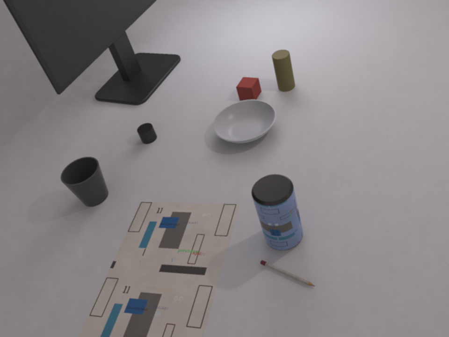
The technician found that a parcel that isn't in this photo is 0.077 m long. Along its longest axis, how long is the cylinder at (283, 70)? 0.094 m
